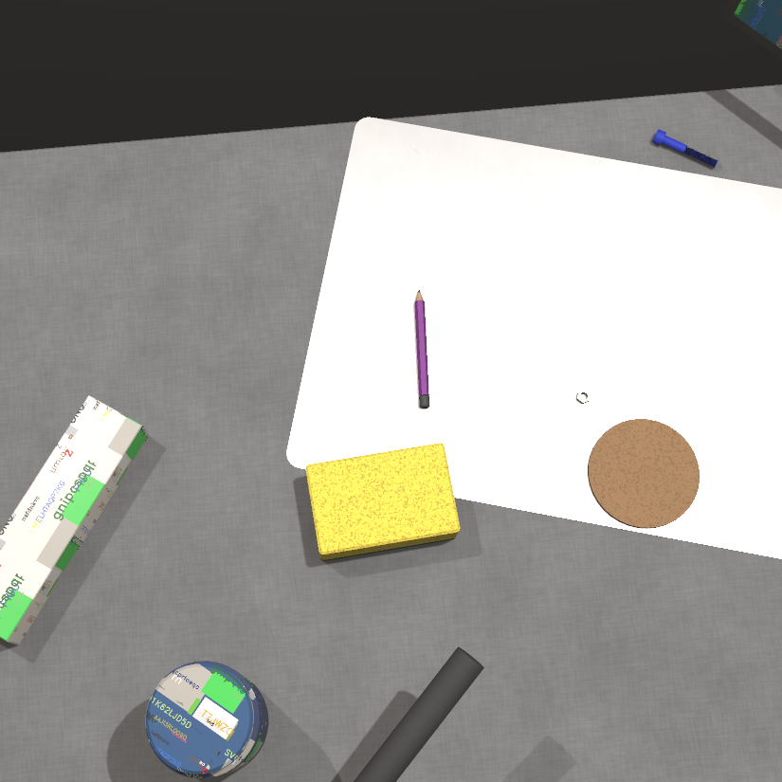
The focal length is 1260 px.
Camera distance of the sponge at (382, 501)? Approx. 97 cm
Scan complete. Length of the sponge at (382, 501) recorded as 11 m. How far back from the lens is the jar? Approx. 84 cm
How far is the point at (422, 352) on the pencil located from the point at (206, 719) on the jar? Approx. 35 cm
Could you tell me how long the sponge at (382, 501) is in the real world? It looks closer to 11 cm, so I'd double-check that 11 m.
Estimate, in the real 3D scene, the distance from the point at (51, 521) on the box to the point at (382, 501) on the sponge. Approx. 25 cm
